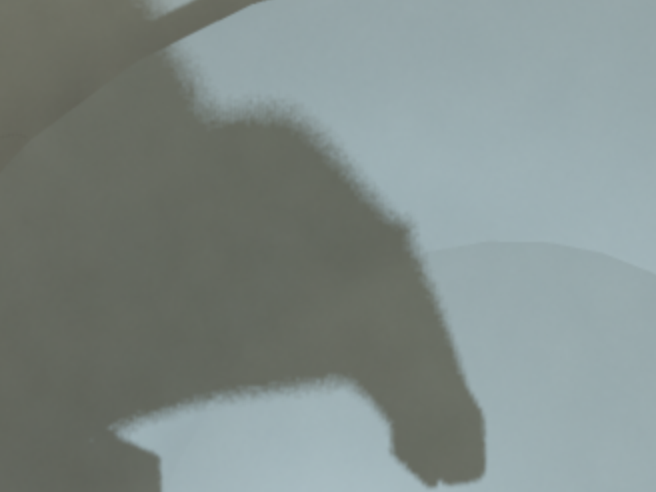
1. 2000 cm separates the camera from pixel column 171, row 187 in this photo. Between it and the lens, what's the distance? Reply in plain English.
That 2000 cm doesn't fit this picture. I'd estimate 15.3 cm.
